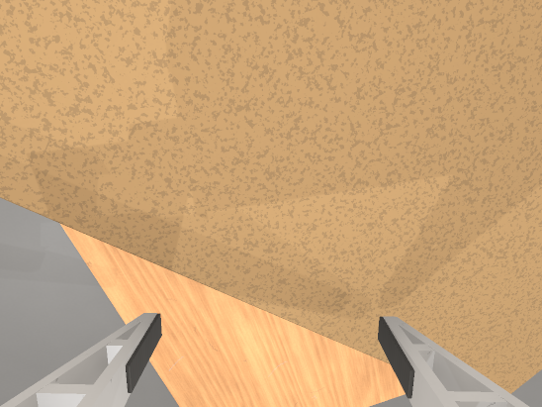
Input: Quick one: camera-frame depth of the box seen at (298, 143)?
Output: 106 mm
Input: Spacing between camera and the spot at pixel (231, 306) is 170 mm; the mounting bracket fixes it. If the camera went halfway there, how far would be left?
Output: 85 mm
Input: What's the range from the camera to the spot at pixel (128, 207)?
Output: 104 mm
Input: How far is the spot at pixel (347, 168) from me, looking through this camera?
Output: 112 mm
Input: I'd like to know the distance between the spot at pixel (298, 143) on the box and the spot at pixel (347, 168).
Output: 18 mm
